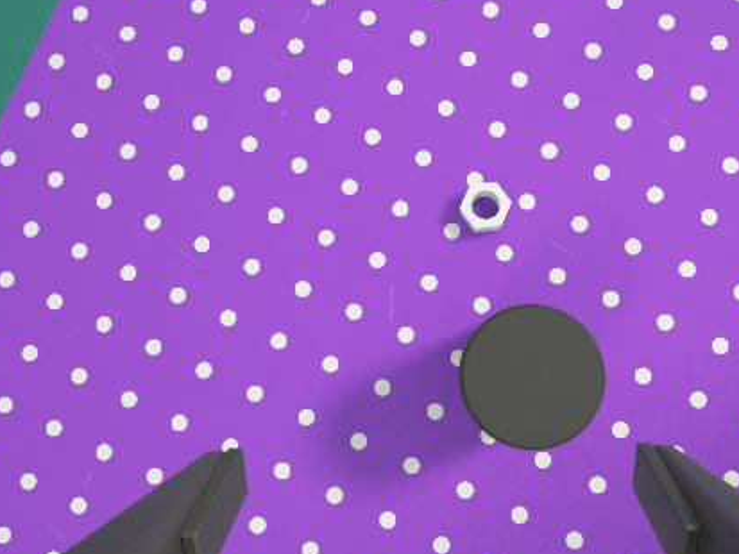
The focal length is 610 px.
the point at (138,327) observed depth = 288 millimeters.
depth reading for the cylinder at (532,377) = 193 millimeters.
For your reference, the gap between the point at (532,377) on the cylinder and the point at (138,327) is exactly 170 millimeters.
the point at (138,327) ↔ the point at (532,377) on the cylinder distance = 170 millimeters.
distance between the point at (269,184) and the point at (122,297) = 78 millimeters.
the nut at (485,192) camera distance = 246 millimeters.
